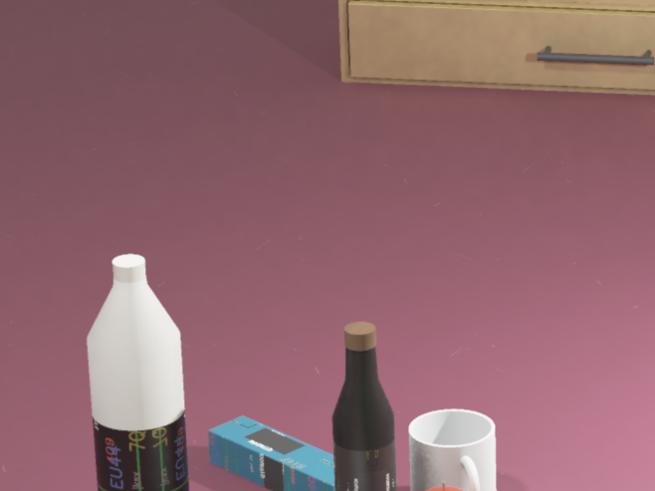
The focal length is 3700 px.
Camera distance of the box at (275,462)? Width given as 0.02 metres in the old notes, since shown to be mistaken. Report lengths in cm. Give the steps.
True size ≈ 5.8 cm
Edges: (266, 487), (288, 437)
Size in pixels = √((288 − 266)² + (487 − 437)²) = 55 px
Depth = focal length × true size ÷ size in pixels = 3700 × 5.8 ÷ 55 = 390.2 cm
